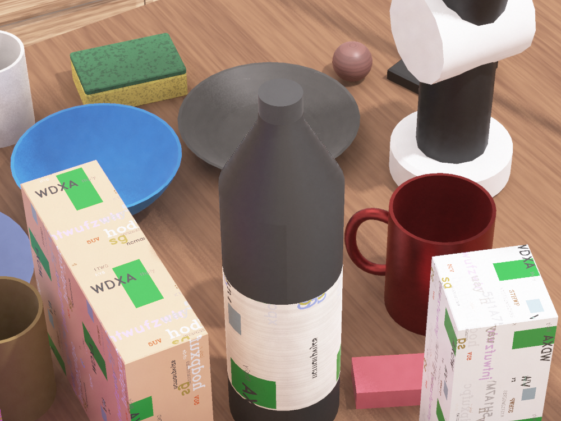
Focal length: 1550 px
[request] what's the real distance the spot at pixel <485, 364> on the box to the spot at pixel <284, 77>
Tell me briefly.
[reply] Looks like 21.2 inches.
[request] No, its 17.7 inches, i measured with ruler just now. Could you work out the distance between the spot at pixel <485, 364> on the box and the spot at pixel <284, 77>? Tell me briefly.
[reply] 17.7 inches
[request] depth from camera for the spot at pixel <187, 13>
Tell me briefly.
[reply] The depth is 53.5 inches.
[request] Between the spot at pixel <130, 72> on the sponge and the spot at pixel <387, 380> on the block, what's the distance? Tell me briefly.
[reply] I get 14.8 inches.
